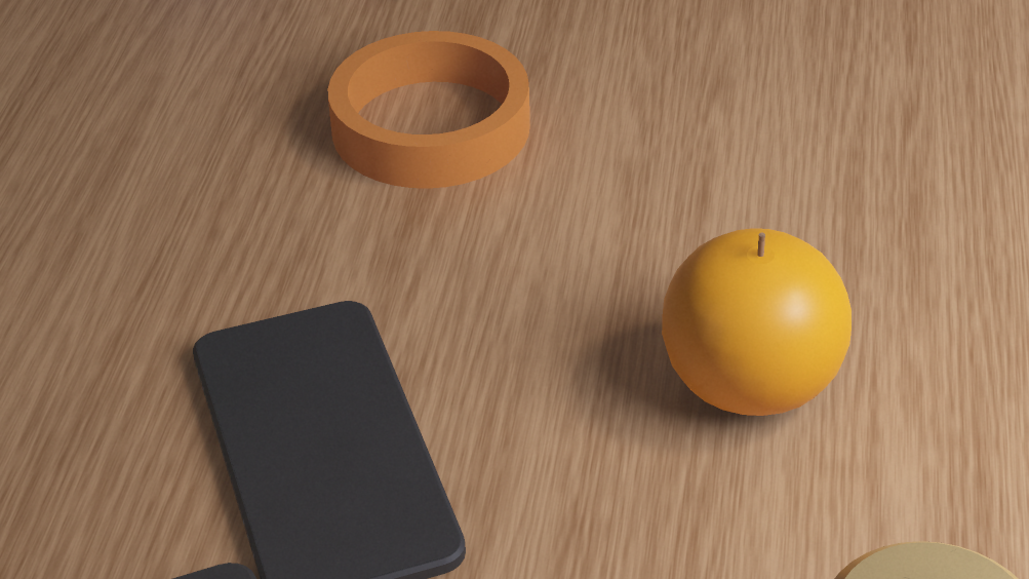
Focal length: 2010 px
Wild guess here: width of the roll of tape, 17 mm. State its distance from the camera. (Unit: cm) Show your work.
Real size ≈ 9.2 cm
Opposite edges: (330, 112), (529, 106)
Size in the image = sqrt((529 - 330)^2 + (112 - 106)^2) = 199 px
Distance = focal length * real size / size in the image = 2010 * 9.2 / 199 = 92.9 cm
